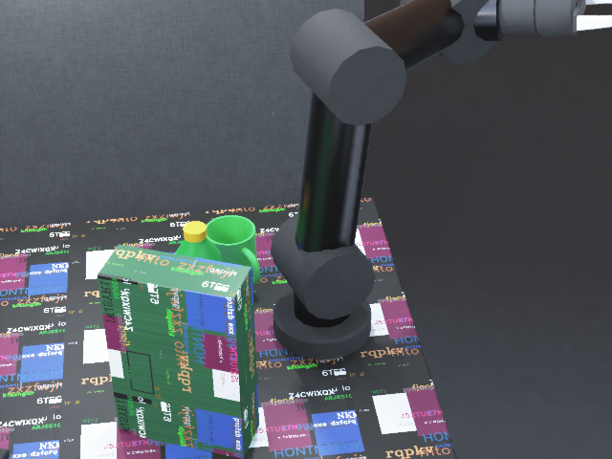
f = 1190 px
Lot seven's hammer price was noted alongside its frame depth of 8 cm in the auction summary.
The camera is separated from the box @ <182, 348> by 135 cm.
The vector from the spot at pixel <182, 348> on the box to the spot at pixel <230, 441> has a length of 14 cm.
